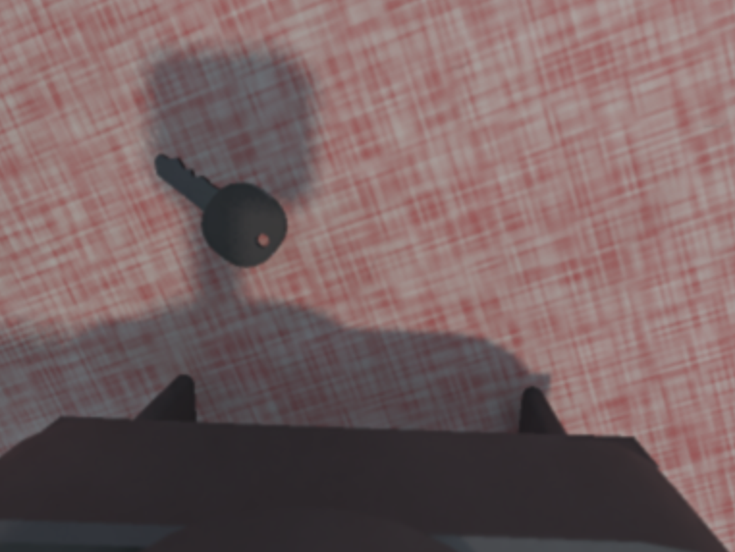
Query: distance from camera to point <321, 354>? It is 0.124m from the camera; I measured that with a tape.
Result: 0.124m
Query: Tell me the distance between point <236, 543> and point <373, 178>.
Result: 0.082m
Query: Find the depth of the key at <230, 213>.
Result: 0.116m
